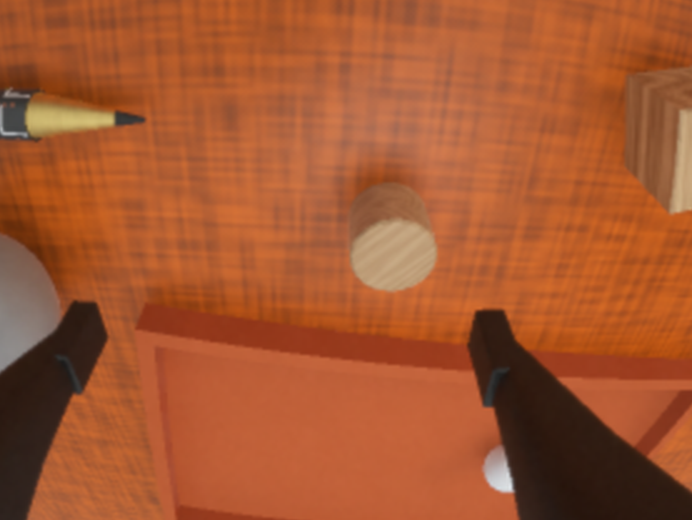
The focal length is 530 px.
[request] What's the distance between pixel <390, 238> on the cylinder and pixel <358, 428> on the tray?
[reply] 0.121 m.
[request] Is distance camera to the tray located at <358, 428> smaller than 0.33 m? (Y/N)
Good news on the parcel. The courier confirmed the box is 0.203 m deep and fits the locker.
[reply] Y.
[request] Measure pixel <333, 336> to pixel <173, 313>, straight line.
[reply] 0.061 m.
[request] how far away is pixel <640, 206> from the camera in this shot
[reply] 0.171 m.
